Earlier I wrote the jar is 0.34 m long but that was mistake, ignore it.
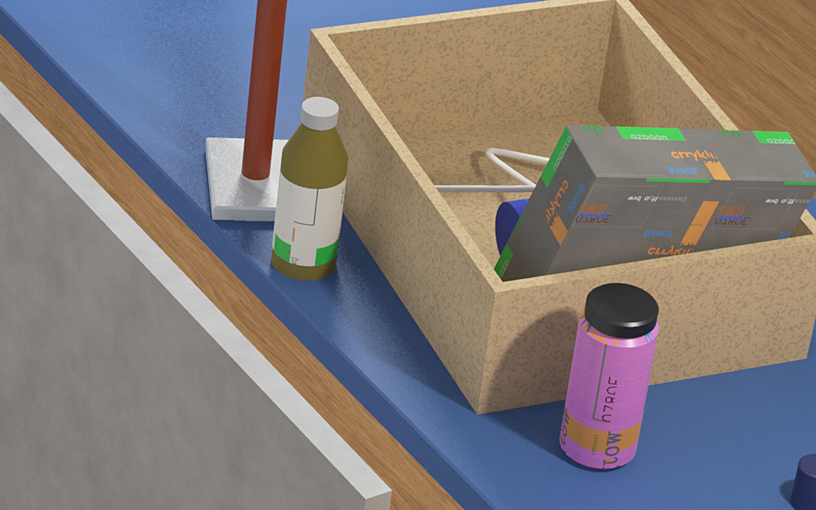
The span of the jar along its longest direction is 0.15 m.
